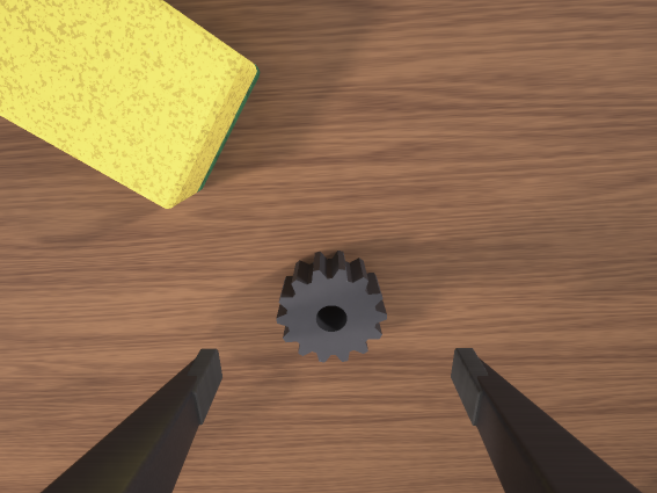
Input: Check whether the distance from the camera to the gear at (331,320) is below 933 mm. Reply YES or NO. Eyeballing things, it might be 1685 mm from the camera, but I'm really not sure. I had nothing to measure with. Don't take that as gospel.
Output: YES
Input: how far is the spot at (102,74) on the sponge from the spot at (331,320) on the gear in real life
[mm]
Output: 129
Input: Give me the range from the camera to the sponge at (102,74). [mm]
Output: 104
